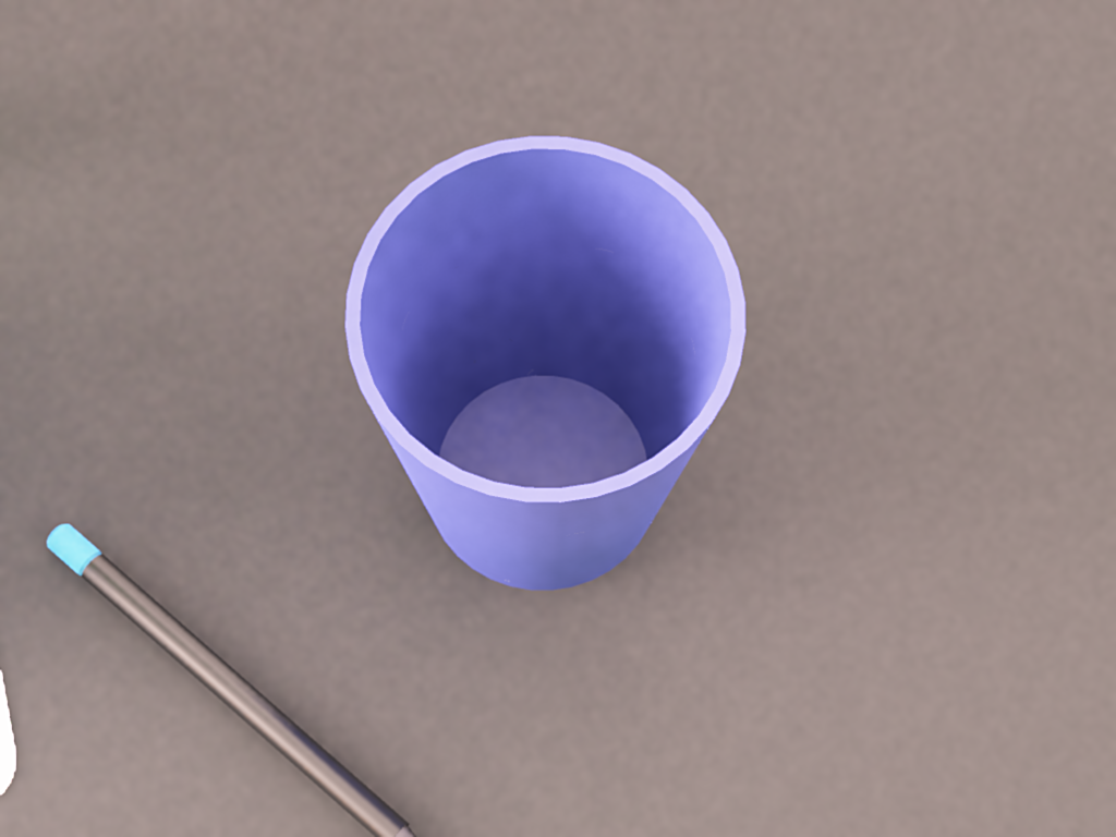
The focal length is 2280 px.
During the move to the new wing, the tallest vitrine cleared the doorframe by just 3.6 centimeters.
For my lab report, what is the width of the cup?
About 8.4 centimeters across.
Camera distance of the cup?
The depth is 57.1 centimeters.
